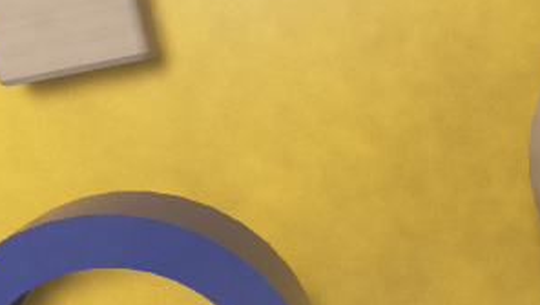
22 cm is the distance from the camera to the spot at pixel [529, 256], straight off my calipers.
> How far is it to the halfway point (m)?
0.11 m
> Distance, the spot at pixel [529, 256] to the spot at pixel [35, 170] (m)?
0.151 m
